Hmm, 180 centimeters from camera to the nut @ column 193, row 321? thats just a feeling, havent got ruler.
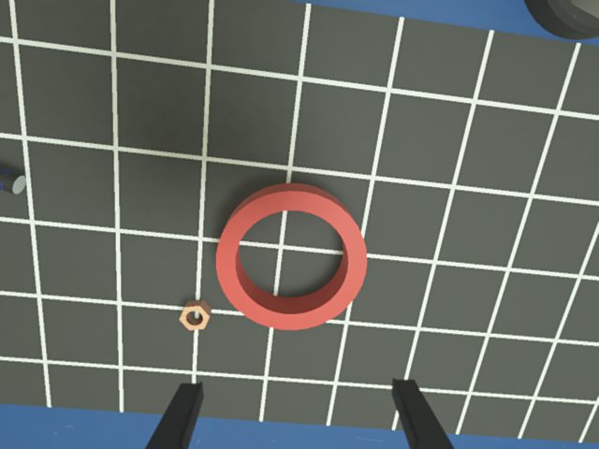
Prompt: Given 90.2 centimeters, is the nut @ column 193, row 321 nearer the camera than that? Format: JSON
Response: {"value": true}

